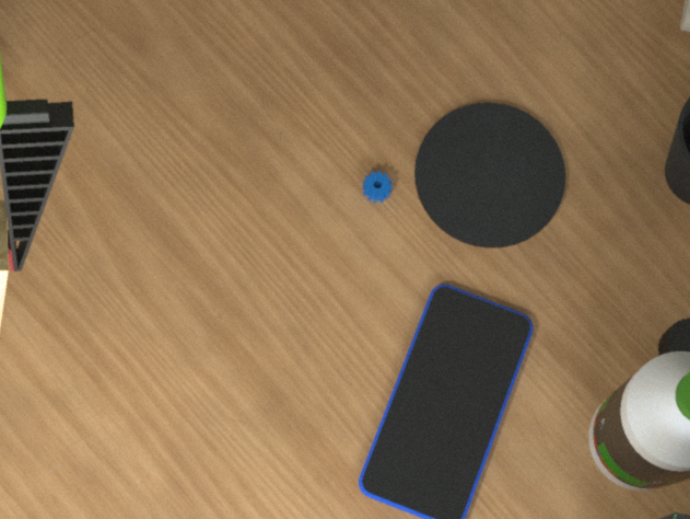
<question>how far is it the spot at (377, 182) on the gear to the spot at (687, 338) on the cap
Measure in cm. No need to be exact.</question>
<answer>23 cm.</answer>
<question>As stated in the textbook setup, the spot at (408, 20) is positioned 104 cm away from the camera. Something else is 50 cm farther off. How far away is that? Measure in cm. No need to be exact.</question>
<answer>154 cm.</answer>
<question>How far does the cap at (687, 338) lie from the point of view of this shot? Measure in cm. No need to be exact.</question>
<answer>96 cm.</answer>
